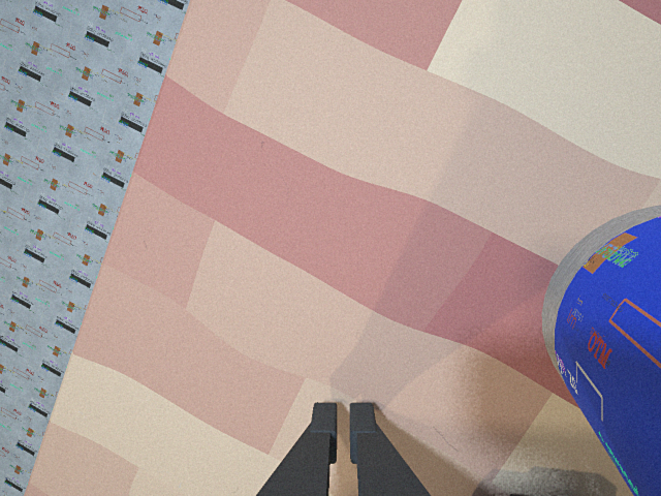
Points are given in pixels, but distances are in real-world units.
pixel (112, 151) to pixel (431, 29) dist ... 1216 millimetres
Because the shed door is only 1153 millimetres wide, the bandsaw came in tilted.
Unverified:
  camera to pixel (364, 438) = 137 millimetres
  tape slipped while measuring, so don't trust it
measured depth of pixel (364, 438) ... 133 millimetres
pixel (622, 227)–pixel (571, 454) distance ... 78 millimetres
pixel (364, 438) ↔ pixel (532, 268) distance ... 72 millimetres
